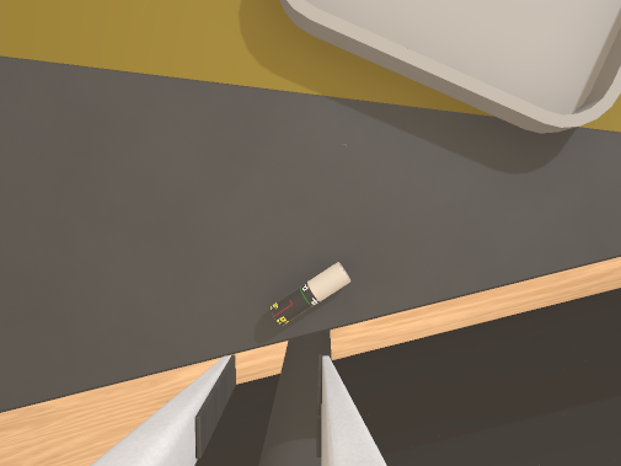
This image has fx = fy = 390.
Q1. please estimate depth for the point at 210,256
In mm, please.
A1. Around 244 mm.

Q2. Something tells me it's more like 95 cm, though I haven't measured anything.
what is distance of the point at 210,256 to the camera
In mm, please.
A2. Around 244 mm.

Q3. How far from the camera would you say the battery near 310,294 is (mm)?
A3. Around 230 mm.

